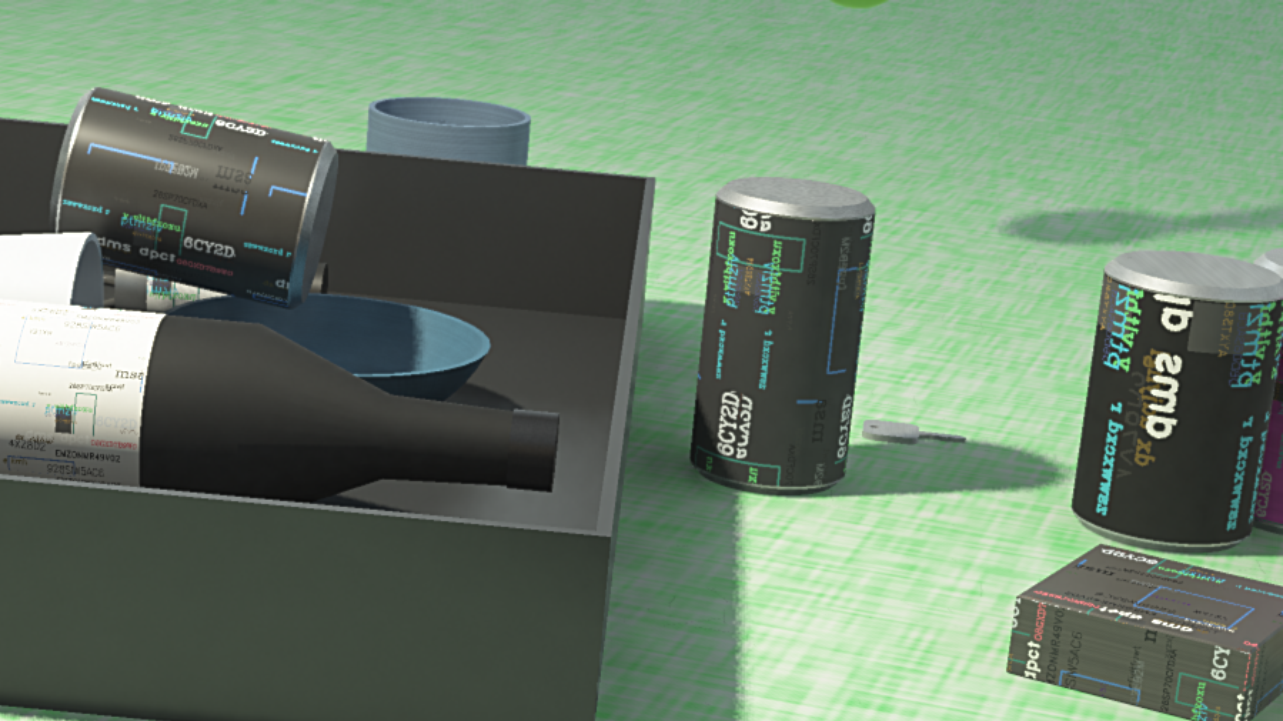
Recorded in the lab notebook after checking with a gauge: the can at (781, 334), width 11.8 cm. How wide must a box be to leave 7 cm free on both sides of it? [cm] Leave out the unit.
25.8
